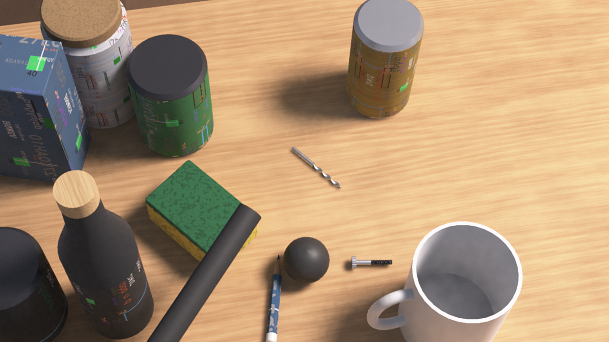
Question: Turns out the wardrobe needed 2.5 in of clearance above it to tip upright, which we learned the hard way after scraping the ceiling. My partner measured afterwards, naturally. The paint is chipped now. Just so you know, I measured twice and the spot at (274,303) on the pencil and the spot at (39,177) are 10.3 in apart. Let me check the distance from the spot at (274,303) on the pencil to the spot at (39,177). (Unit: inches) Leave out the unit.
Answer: 10.3

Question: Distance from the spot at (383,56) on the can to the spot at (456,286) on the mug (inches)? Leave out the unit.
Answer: 8.7

